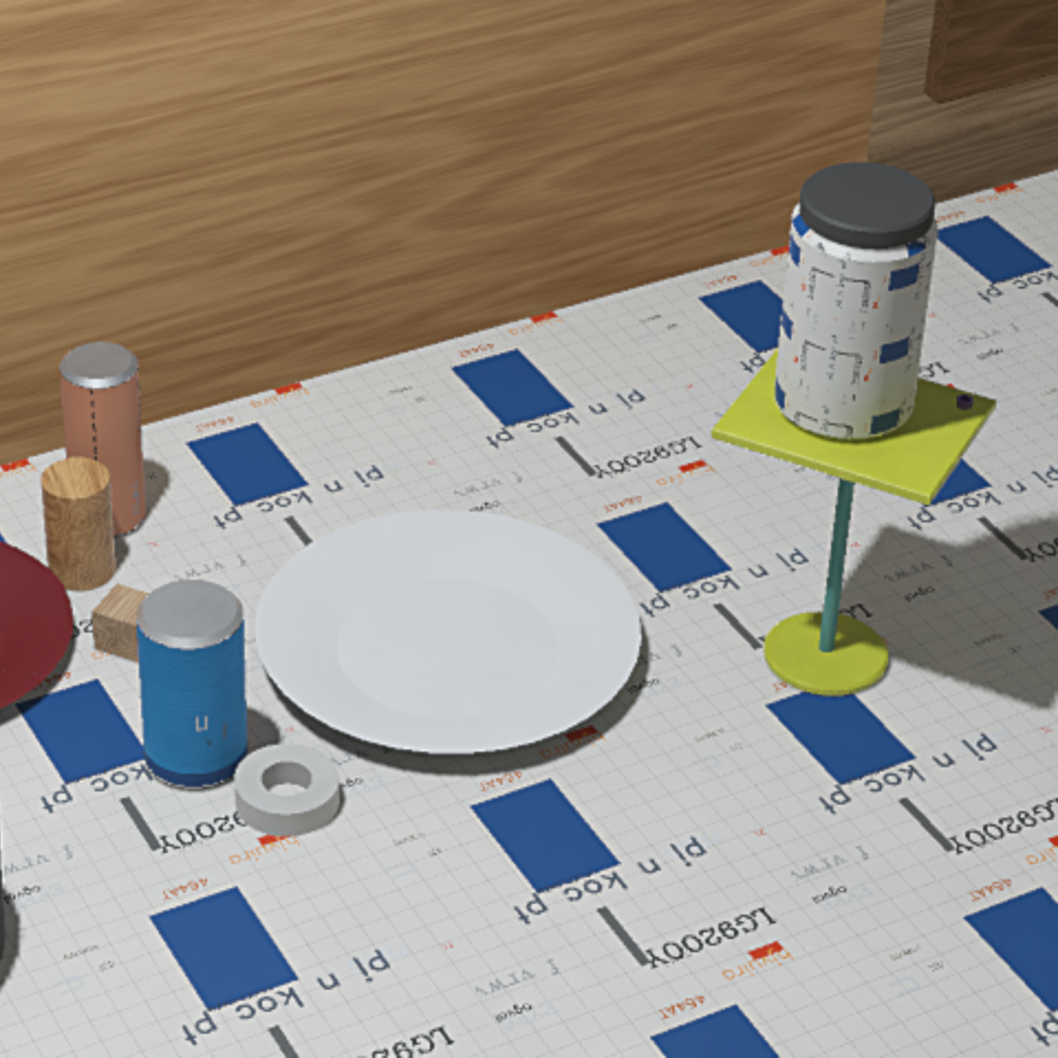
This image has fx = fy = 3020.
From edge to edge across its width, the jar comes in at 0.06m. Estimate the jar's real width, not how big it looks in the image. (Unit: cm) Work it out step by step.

True span ~ 6.0 cm (your figure)
So the width is 6.0 cm.
